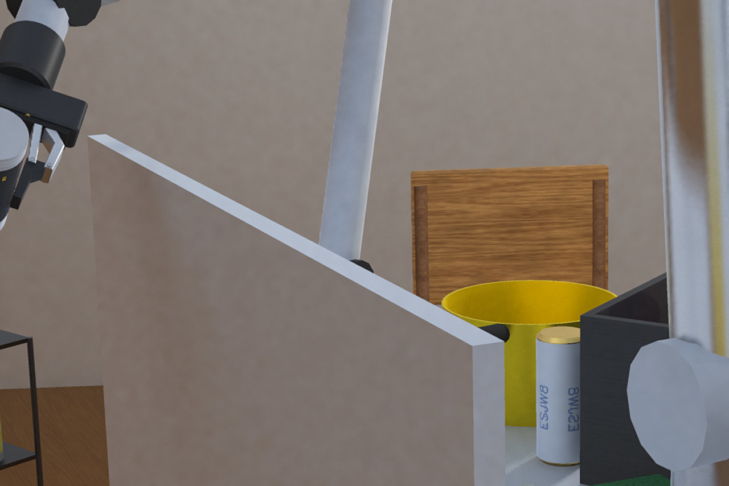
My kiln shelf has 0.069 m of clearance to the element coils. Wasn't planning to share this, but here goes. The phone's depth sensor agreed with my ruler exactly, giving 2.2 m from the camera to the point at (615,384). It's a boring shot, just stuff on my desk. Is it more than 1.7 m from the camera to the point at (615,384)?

yes

